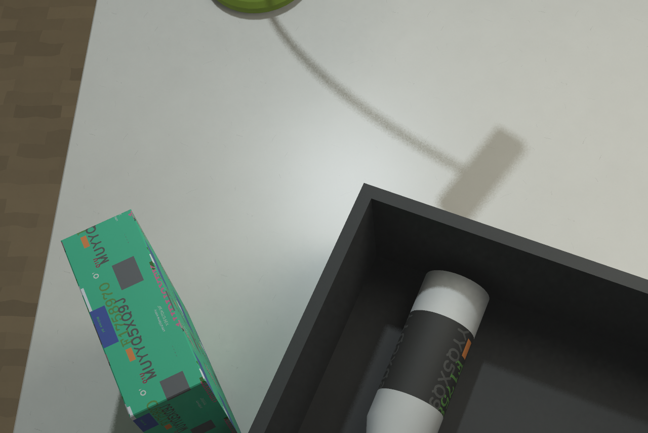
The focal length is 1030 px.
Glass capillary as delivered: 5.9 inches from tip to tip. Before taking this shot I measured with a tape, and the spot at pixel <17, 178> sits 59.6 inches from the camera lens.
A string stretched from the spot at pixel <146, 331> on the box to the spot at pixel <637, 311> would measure 12.4 inches.
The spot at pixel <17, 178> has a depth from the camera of 59.6 inches.
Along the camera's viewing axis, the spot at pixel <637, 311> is 26.2 inches out.
